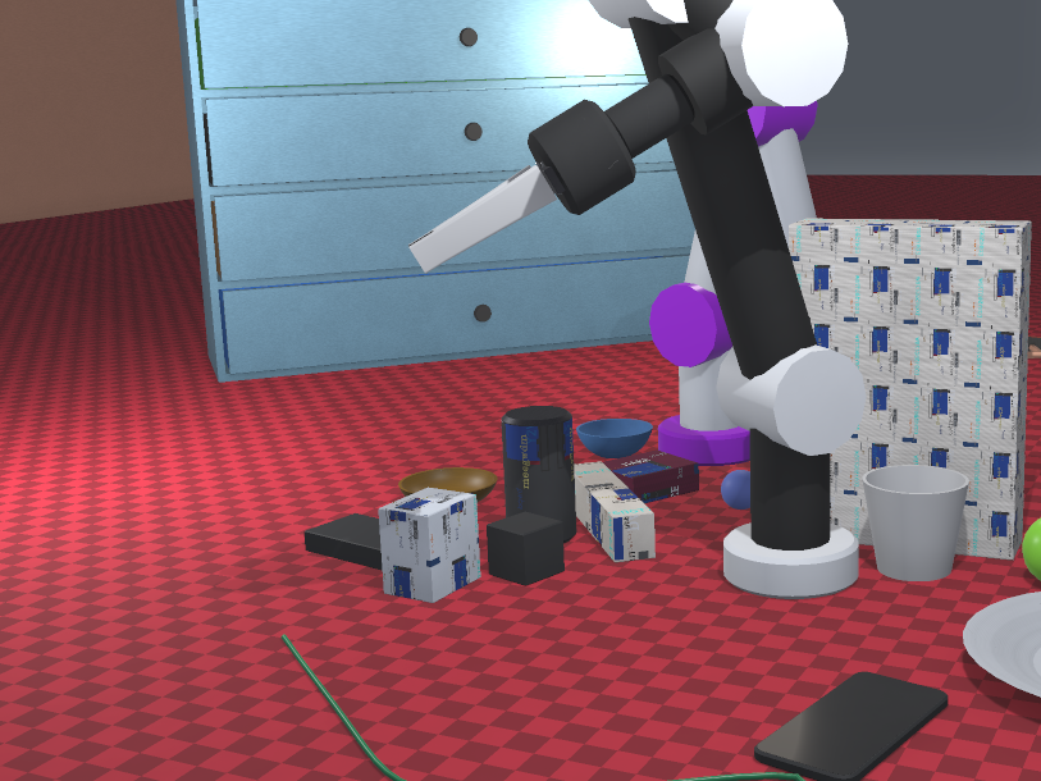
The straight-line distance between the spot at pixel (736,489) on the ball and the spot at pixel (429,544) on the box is 350 millimeters.
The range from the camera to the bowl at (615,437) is 1584 millimeters.
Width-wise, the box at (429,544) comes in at 83 millimeters.
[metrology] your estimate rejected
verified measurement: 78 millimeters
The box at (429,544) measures 78 millimeters across.
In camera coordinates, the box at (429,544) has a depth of 1102 millimeters.
